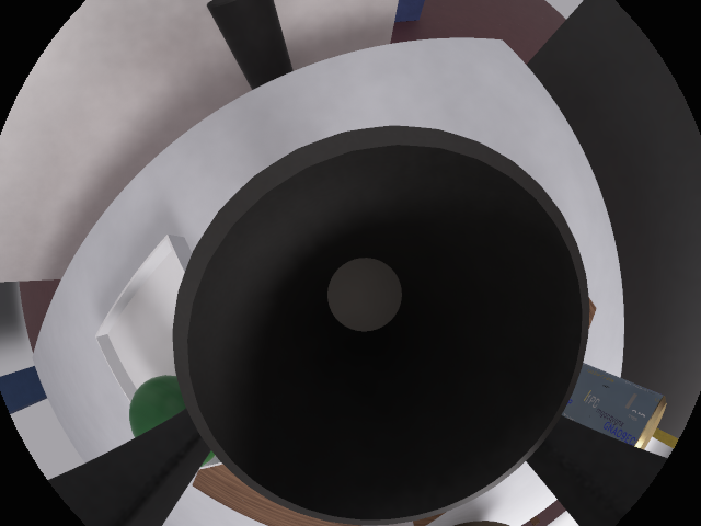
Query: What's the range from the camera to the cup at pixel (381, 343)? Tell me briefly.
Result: Roughly 4.5 in from the viewpoint.
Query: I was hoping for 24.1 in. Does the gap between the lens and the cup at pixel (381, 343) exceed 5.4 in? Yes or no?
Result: No.
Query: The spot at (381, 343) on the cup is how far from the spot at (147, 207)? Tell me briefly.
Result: Around 8.2 in.
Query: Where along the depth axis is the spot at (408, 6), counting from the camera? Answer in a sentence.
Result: It's 25.3 in away.
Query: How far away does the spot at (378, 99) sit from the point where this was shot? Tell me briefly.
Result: Approximately 5.5 in.
